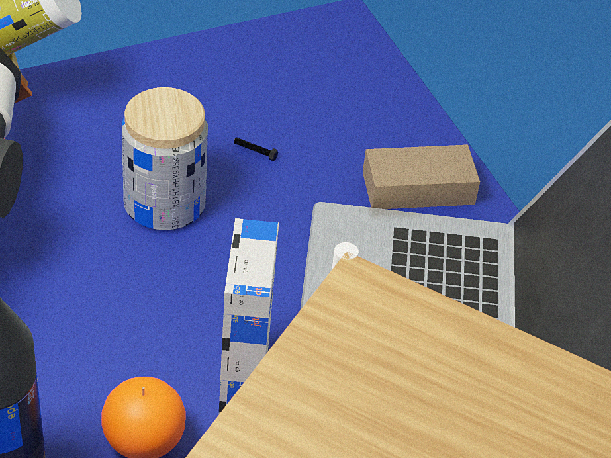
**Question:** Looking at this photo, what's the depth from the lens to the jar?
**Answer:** The depth of the jar is 4.7 ft.

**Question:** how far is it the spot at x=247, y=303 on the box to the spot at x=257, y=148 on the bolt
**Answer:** The vector from the spot at x=247, y=303 on the box to the spot at x=257, y=148 on the bolt has a length of 1.3 ft.

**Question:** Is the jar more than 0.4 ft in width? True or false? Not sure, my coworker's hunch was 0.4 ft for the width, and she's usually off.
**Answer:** false

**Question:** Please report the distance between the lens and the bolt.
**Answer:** Measured from the camera, the bolt is 5.3 ft away.

